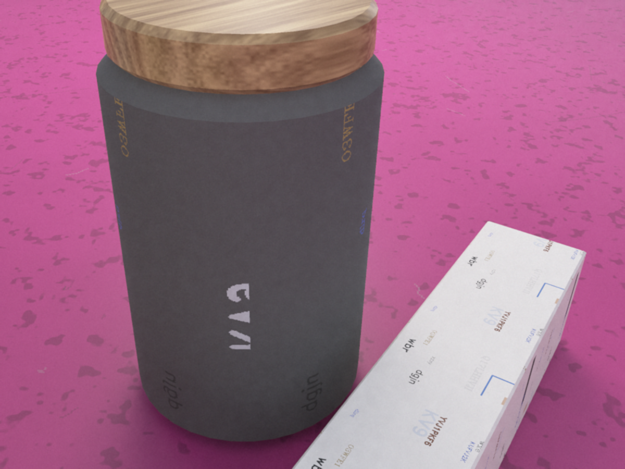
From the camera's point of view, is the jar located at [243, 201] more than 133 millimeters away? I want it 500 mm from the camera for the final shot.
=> Yes.
